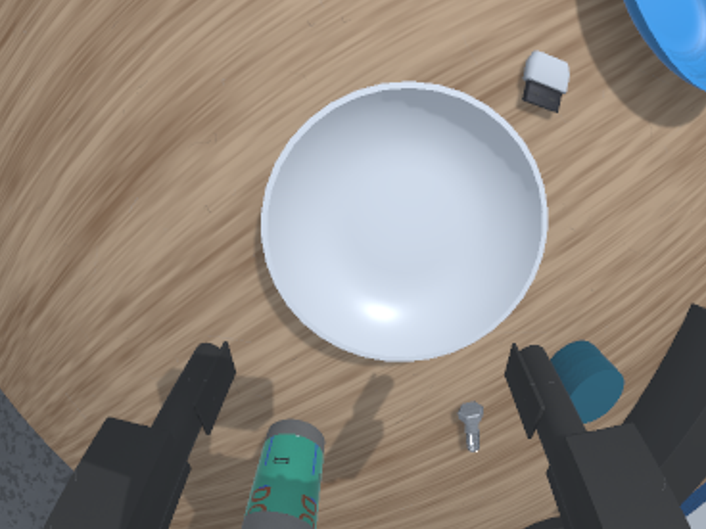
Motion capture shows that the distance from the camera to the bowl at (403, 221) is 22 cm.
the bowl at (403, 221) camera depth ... 22 cm
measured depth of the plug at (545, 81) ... 18 cm
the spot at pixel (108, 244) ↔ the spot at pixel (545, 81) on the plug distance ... 32 cm
